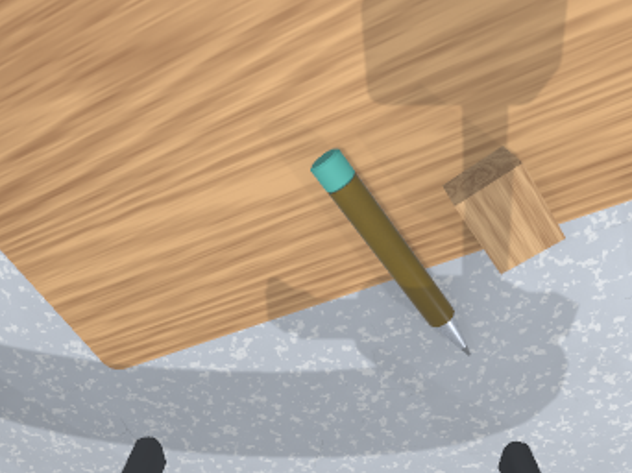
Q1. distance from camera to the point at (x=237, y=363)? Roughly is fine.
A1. 9 inches

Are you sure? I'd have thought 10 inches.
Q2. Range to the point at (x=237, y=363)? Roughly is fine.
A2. 9 inches

